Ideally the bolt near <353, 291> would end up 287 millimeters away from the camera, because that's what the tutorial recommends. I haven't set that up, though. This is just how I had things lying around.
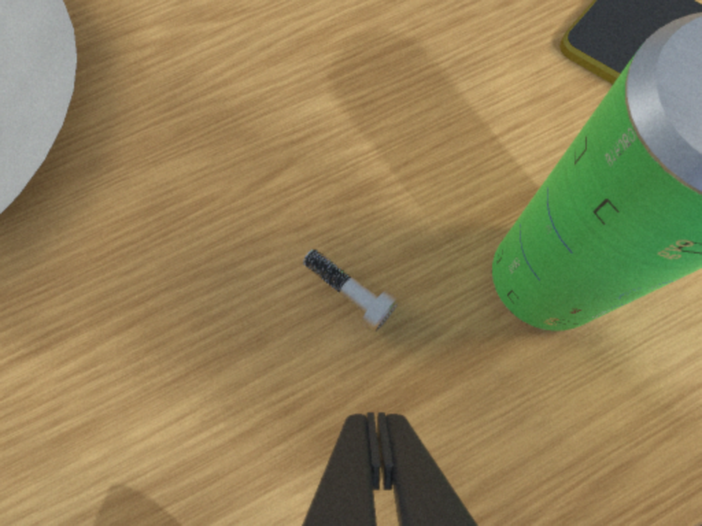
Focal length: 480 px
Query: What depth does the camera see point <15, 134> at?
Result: around 252 millimeters
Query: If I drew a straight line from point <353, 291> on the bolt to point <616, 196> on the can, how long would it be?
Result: around 120 millimeters
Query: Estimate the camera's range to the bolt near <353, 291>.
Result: around 215 millimeters
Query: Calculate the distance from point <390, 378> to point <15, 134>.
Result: around 231 millimeters
